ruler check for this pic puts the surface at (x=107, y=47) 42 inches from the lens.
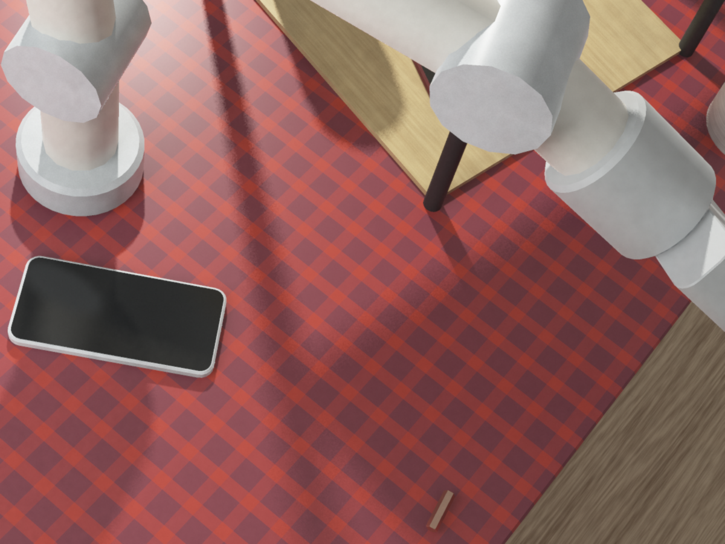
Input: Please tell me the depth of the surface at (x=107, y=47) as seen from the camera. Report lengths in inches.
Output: The camera is 42 inches from the surface at (x=107, y=47).
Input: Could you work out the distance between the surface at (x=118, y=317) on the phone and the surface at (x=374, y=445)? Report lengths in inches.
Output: It comes to 9.8 inches.
